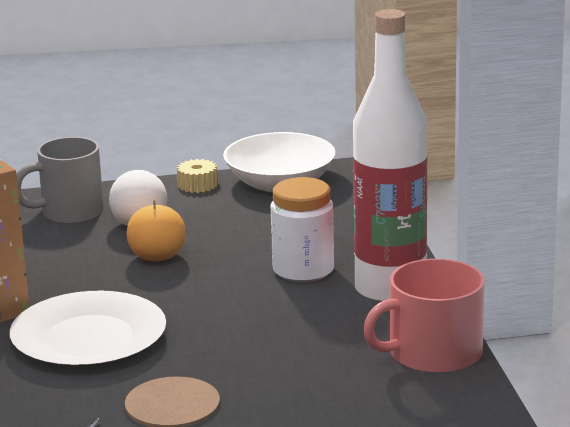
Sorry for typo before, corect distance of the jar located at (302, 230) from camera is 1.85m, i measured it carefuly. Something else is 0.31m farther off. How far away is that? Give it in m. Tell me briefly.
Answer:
Going by the figure you gave, it's 2.16m.
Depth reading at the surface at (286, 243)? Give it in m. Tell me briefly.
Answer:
Depth: 1.86m.
